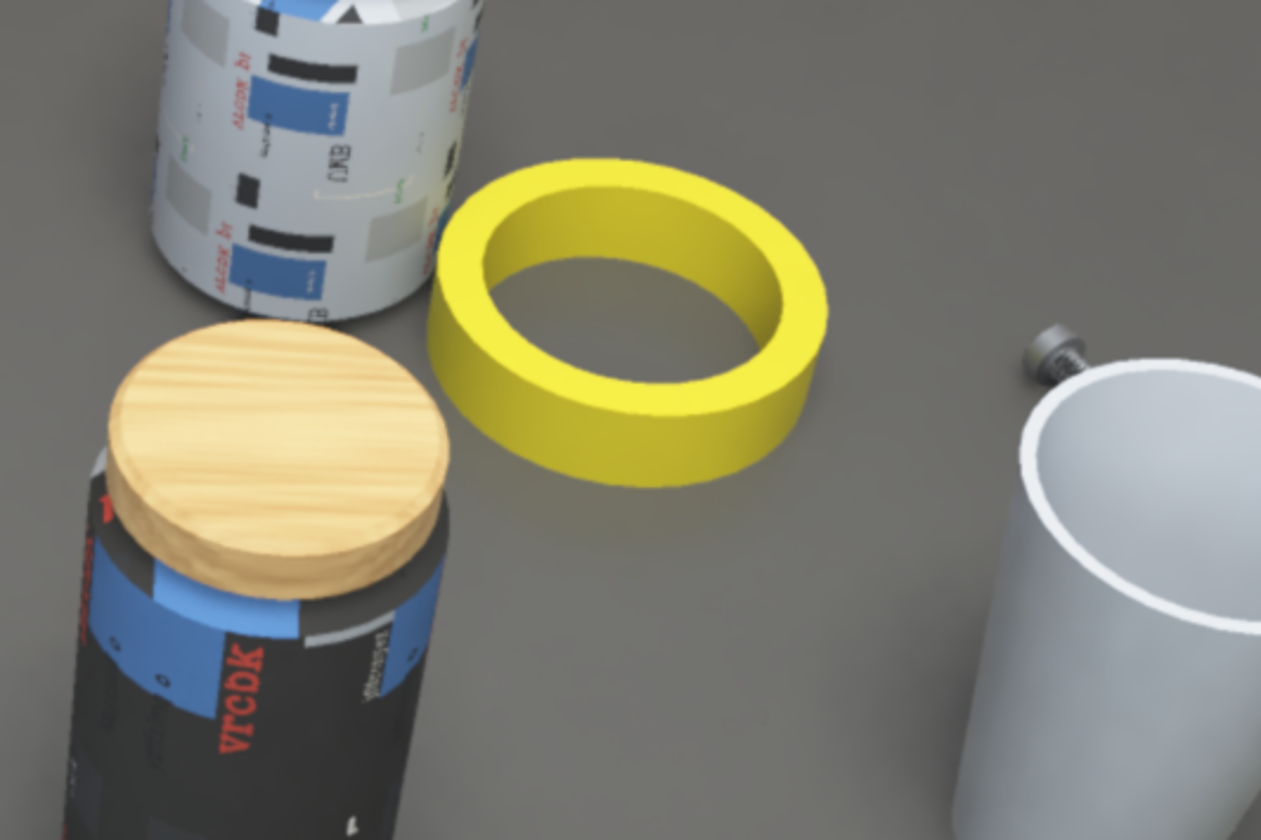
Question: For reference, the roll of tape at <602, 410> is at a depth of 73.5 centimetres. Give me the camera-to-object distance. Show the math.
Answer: Distance ≈ 73.5 cm (as stated)
Answer: 73.5 cm
